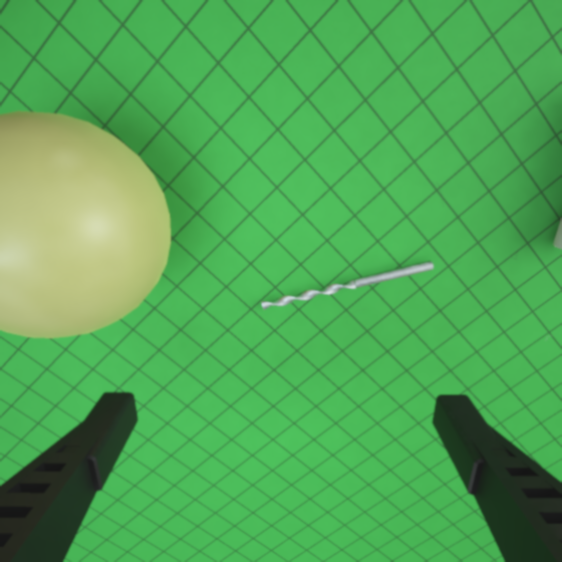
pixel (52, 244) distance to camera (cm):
8
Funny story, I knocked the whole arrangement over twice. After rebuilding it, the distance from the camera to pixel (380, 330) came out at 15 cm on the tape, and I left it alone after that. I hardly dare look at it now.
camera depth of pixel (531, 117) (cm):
12
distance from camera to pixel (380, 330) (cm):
15
